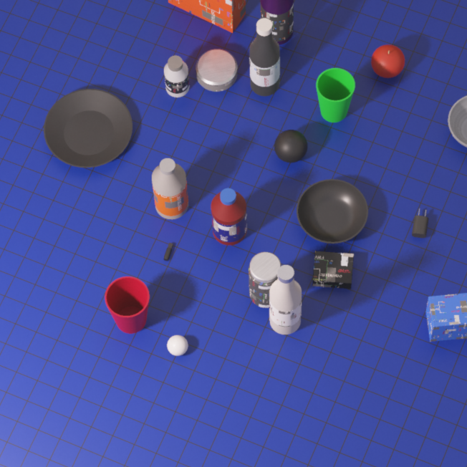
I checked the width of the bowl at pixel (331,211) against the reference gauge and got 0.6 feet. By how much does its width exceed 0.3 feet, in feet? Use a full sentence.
It works out to 0.3 feet.
